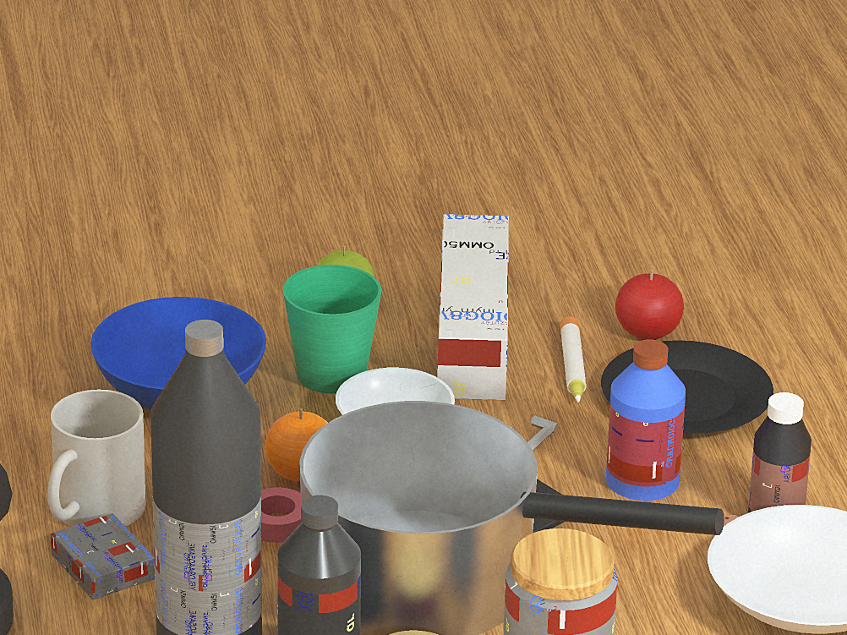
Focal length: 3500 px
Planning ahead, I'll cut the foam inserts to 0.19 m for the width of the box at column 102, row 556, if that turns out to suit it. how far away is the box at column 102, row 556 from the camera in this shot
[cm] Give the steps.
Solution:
Physical size: about 6.9 cm
Endpoints: (64, 568), (141, 543)
Size in pixels = sqrt((141 - 64)^2 + (568 - 543)^2) = 81 px
Distance = focal length * physical size / size in pixels = 3500 * 6.9 / 81 = 298.1 cm
